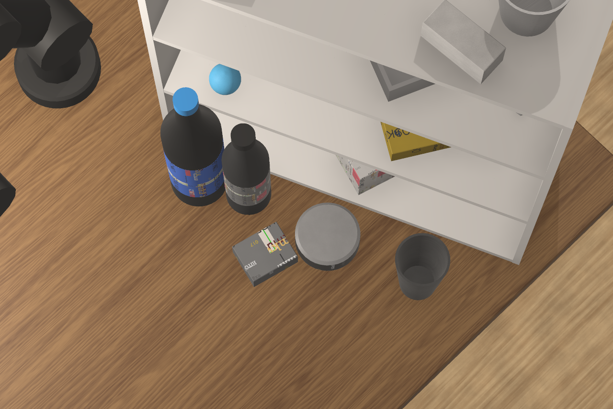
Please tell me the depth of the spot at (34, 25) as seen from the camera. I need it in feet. 7.6 ft
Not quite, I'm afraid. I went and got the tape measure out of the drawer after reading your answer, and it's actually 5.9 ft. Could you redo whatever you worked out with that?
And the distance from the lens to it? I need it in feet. 5.9 ft
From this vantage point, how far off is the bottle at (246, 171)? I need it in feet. 6 ft
